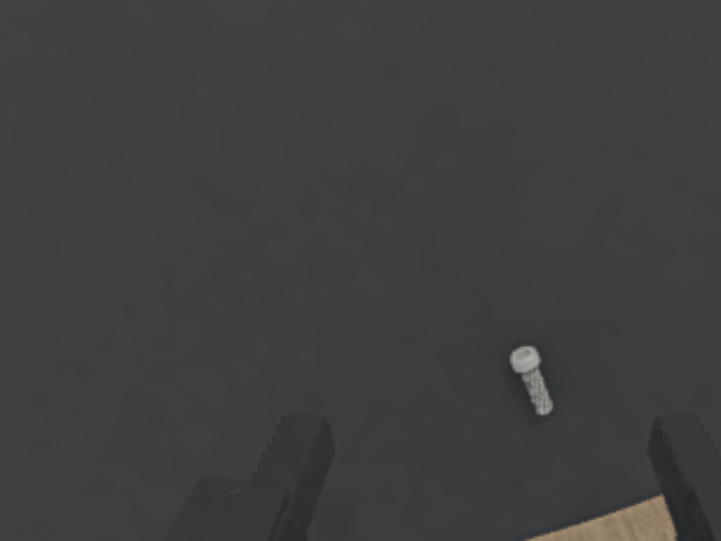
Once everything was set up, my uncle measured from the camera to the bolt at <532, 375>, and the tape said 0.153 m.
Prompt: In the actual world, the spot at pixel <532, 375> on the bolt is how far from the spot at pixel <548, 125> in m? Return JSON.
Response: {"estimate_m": 0.08}

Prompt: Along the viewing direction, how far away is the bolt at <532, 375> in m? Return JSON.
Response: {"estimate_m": 0.153}

